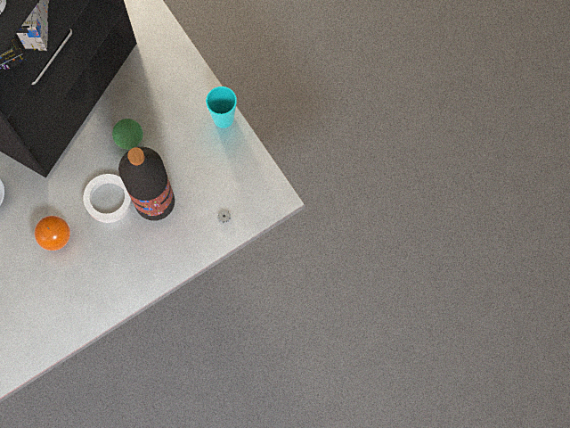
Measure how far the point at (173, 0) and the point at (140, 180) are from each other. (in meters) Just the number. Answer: 1.22
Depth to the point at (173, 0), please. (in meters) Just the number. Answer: 2.97
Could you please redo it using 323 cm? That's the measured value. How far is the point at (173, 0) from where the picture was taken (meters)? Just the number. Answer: 3.23
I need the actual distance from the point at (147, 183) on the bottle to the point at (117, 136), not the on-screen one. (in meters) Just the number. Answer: 0.29
